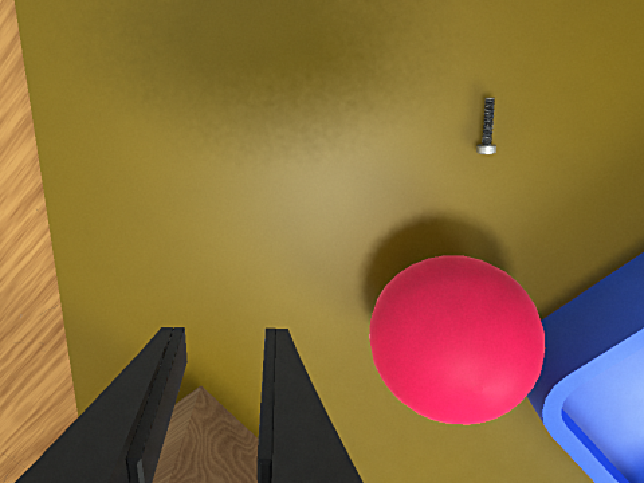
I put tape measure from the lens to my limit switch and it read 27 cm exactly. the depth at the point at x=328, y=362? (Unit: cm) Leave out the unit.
25
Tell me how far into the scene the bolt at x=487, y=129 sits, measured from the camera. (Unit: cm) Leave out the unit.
20.5
